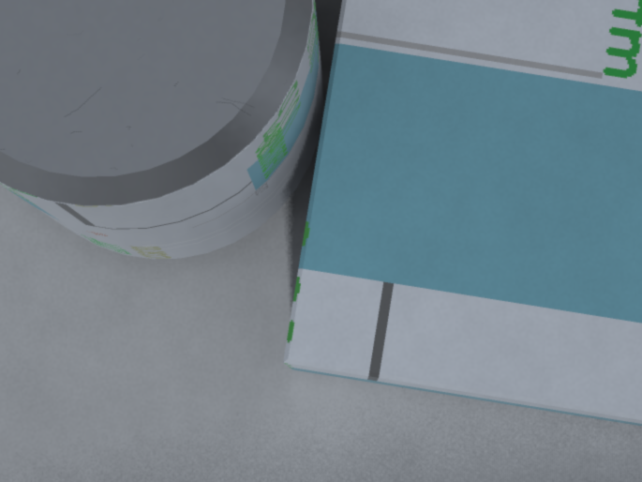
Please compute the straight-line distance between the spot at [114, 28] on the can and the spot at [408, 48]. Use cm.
The distance from the spot at [114, 28] on the can to the spot at [408, 48] is 7.5 cm.

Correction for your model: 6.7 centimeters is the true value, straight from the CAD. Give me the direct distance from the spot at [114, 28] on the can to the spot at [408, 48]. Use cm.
The direct distance between the spot at [114, 28] on the can and the spot at [408, 48] works out to 6.7 cm.

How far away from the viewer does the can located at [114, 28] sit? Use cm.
The can located at [114, 28] has a depth from the camera of 29.8 cm.

